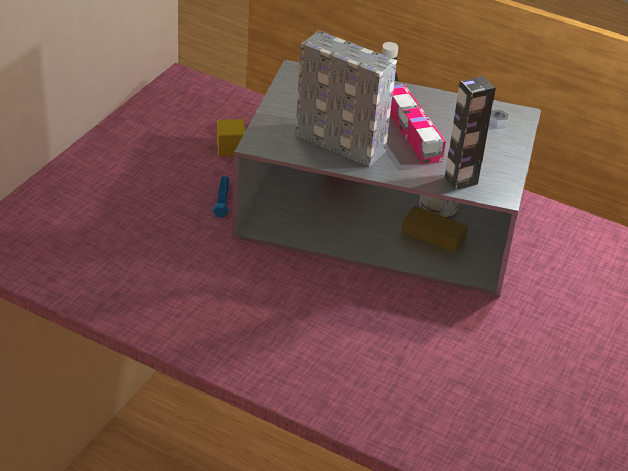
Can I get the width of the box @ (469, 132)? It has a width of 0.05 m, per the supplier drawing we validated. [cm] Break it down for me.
Actual size = 5.0 cm (given)
Answer: 5.0 cm
